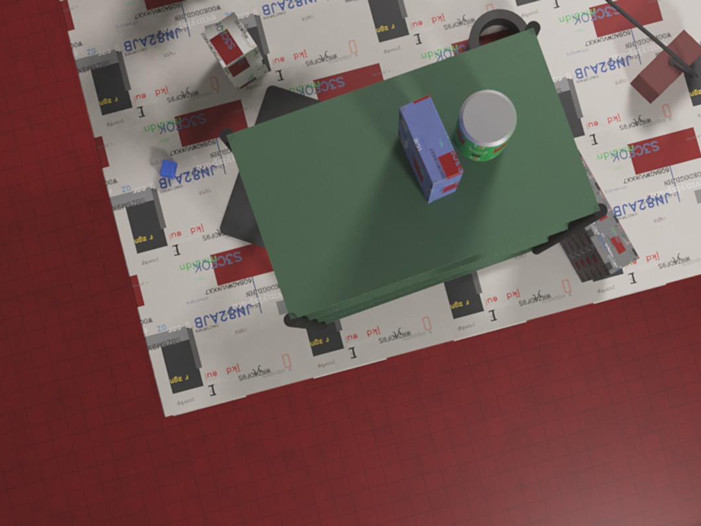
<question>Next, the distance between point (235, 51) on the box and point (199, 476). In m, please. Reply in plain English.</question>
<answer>About 1.28 meters apart.</answer>
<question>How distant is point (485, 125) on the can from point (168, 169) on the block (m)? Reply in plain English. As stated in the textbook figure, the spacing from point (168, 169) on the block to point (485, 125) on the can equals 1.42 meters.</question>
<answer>It's 1.42 meters, as stated.</answer>
